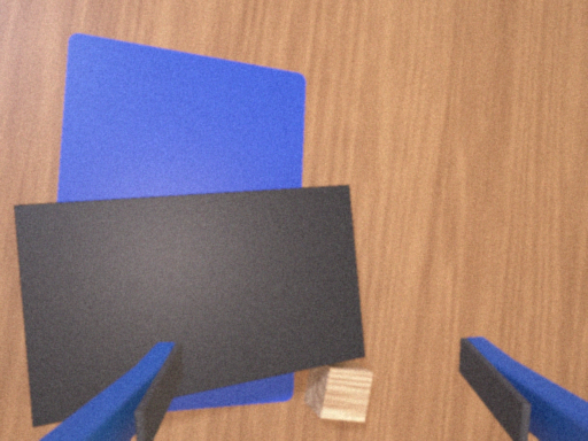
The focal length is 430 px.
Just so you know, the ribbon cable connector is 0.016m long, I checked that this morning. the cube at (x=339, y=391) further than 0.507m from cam No
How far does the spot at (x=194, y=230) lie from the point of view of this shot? The spot at (x=194, y=230) is at a depth of 0.327m.
